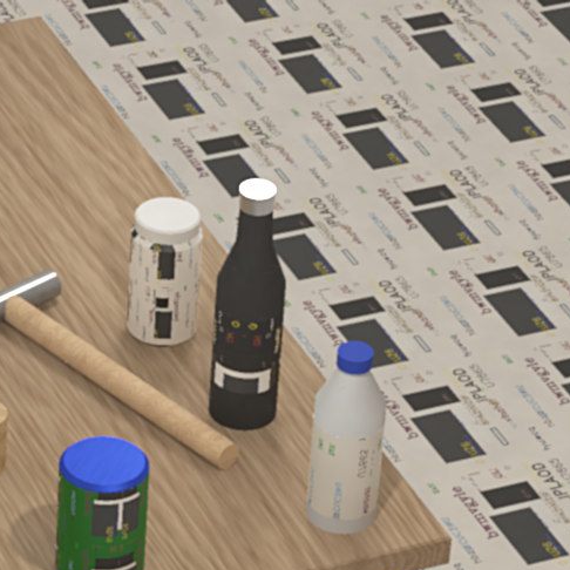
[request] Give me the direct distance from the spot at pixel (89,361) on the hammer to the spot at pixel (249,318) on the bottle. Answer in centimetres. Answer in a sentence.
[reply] Going straight from the spot at pixel (89,361) on the hammer to the spot at pixel (249,318) on the bottle covers 18 cm.
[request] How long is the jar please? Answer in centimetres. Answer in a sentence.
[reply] The true length of the jar, not its pixel size, is 13 cm.
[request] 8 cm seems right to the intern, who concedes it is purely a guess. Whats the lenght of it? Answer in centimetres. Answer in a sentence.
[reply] The overall length of the jar works out to 13 cm.
